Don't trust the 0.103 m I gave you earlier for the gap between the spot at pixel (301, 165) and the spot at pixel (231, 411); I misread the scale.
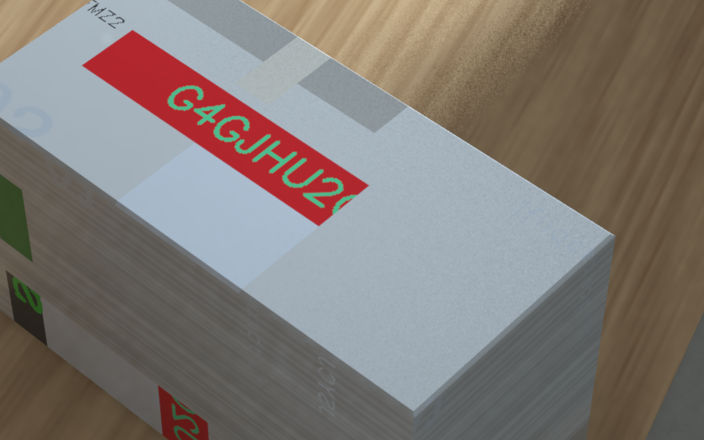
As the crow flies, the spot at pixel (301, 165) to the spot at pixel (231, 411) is 0.056 m.
